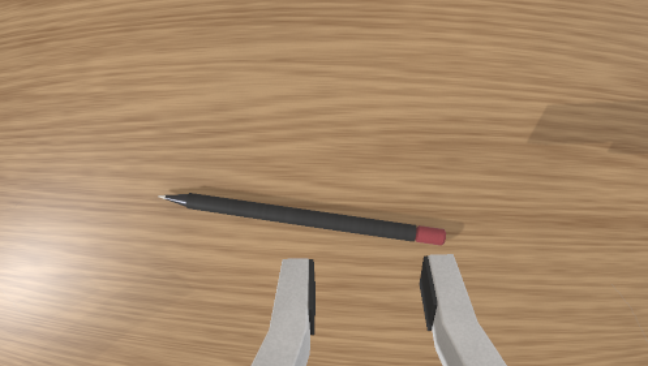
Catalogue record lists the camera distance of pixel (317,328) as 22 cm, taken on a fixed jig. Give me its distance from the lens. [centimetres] 22
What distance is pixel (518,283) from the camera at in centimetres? 20
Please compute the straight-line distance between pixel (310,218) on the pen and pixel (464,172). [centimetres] 7
